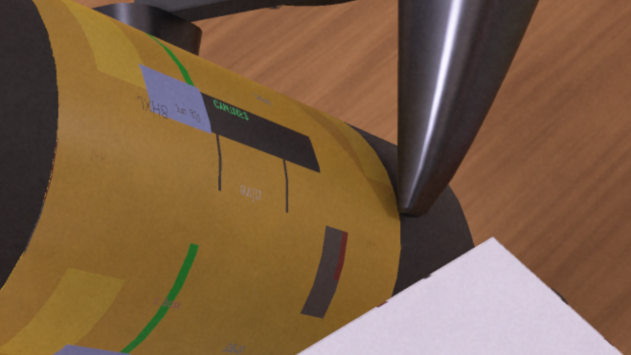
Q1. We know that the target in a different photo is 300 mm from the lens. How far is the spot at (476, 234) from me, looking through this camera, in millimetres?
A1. 492 millimetres

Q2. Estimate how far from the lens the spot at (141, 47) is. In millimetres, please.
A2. 241 millimetres

